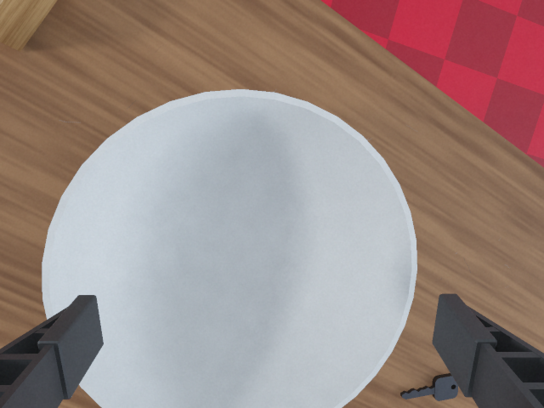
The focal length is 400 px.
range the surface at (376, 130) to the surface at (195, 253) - 14 centimeters
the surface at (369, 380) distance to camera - 21 centimeters
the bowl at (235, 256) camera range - 25 centimeters
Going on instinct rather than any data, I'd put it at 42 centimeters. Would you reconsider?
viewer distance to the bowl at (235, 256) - 25 centimeters
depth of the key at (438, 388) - 30 centimeters
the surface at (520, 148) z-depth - 28 centimeters
